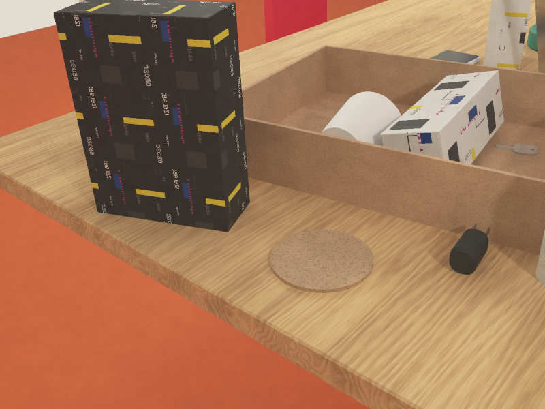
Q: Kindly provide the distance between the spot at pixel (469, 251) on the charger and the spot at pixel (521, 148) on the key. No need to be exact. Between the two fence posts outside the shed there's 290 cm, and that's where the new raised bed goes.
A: 28 cm
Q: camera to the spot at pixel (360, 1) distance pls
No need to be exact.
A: 518 cm
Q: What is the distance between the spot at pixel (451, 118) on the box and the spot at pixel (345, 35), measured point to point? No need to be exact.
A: 67 cm
